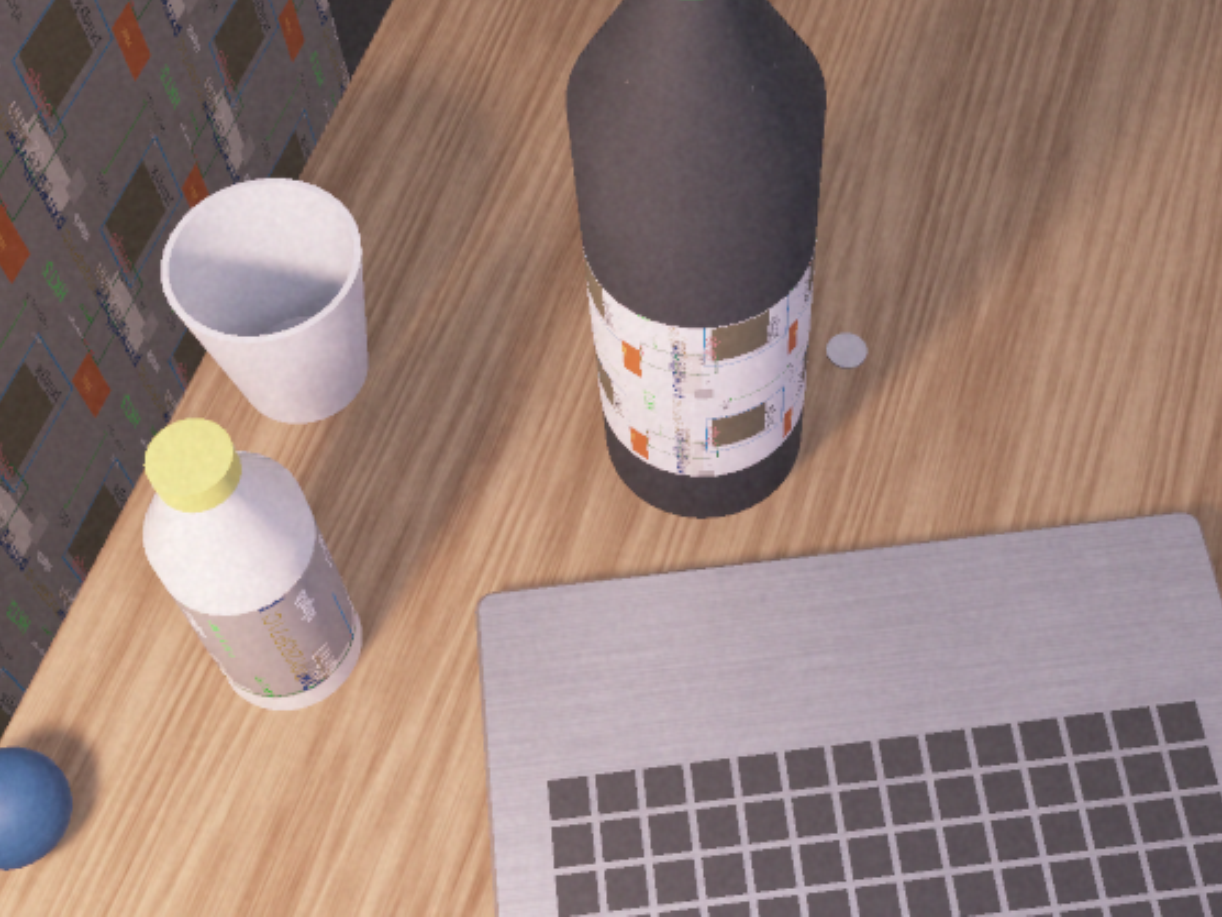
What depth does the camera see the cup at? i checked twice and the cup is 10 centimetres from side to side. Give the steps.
Physical size ≈ 10.0 cm, as given
Opposite edges: (209, 198), (361, 382)
Size in pixels = √((361 − 209)² + (382 − 198)²) = 239 px
Focal length ≈ 1780 px
Depth = focal length × physical size / size in pixels = 1780 × 10.0 / 239 = 74.5 cm
